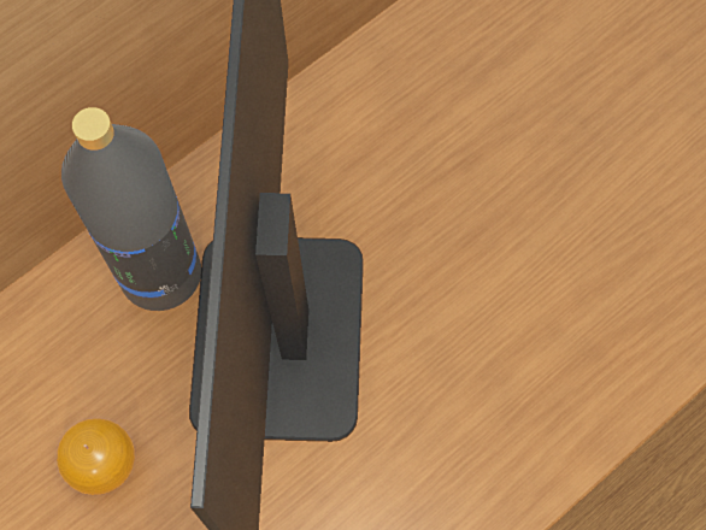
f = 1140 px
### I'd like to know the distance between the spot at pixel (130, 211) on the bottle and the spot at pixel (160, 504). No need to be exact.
around 31 cm

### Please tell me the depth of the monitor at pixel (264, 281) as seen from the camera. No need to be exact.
around 97 cm

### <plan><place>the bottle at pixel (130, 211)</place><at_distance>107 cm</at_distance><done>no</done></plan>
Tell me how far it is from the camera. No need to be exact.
around 98 cm

